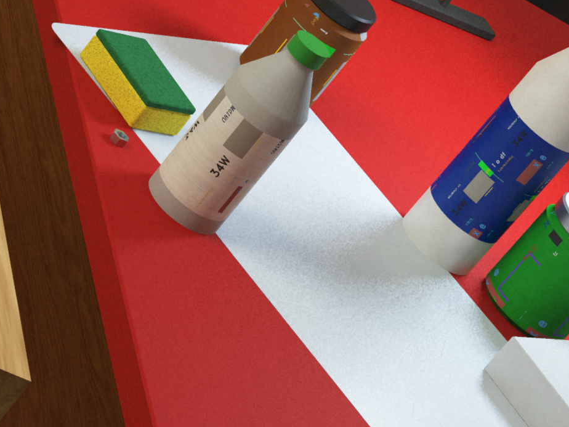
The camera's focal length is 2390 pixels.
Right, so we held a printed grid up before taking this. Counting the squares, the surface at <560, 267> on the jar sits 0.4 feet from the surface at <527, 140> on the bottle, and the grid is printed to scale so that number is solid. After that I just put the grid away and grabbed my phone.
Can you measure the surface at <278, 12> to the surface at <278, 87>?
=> 1.2 feet.
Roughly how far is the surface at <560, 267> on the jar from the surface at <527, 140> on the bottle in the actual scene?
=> 0.4 feet.
